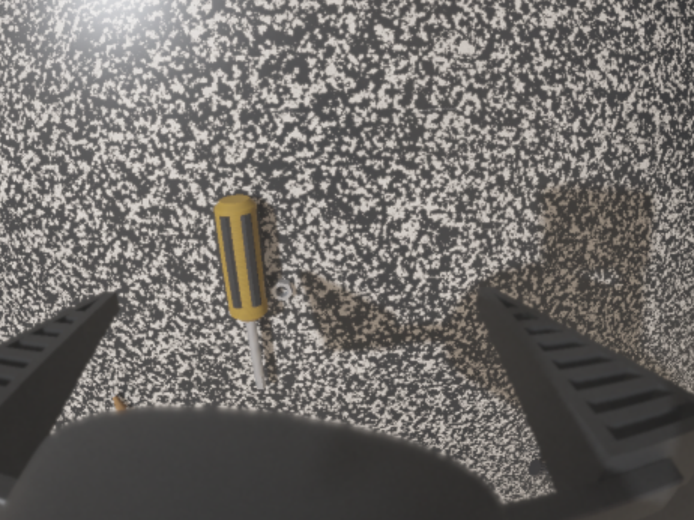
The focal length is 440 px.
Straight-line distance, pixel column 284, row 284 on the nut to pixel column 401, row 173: 8 centimetres.
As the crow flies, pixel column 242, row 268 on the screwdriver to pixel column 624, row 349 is 26.8 centimetres.
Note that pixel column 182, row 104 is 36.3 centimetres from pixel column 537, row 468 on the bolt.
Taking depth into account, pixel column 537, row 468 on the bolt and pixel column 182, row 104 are 36.3 centimetres apart.
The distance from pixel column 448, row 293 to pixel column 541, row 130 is 10.3 centimetres.
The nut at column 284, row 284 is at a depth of 22.4 centimetres.
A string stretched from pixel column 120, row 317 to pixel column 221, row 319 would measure 6.3 centimetres.
